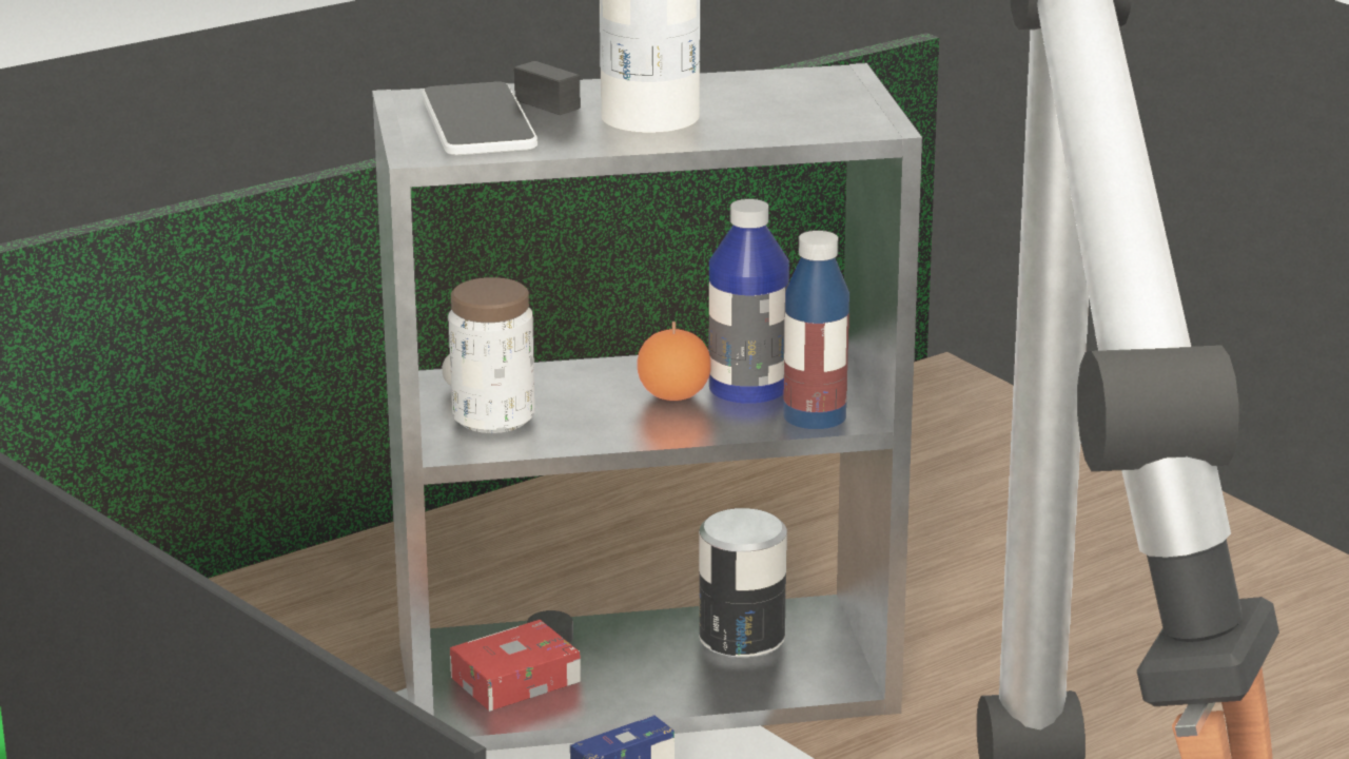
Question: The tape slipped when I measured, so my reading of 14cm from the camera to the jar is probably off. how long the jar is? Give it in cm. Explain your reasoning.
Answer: Depth ≈ 220.6 cm
Edges: (489, 277), (493, 432)
Apparent size = √((493 − 489)² + (432 − 277)²) = 155 px
Focal length ≈ 2800 px
Real size = depth × apparent size ÷ focal length = 220.6 × 155 ÷ 2800 = 12.2 cm
